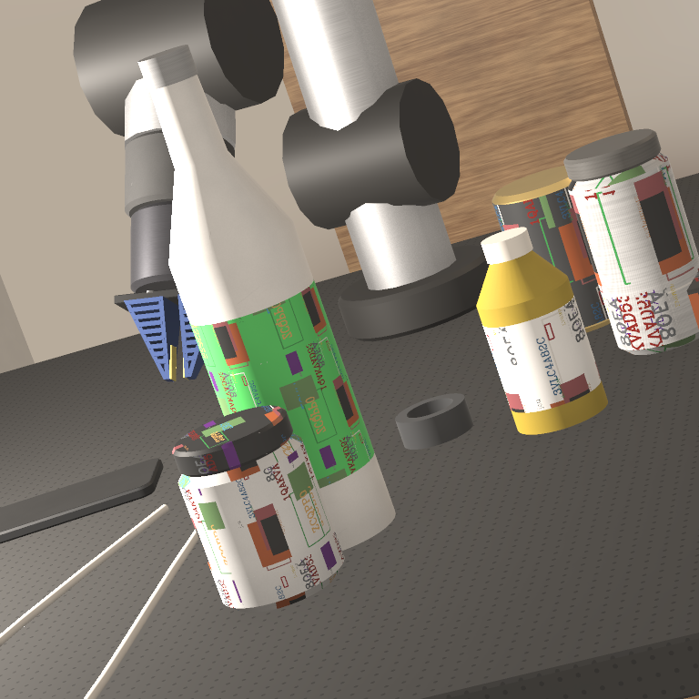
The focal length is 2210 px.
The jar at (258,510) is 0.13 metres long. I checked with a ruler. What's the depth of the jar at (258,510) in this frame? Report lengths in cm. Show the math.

Real size ≈ 13.0 cm (as stated)
Edges: (224, 417), (291, 603)
Size in pixels = √((291 - 224)² + (603 - 417)²) = 198 px
Distance = focal length · real size / size in pixels = 2210 · 13.0 / 198 = 145.1 cm
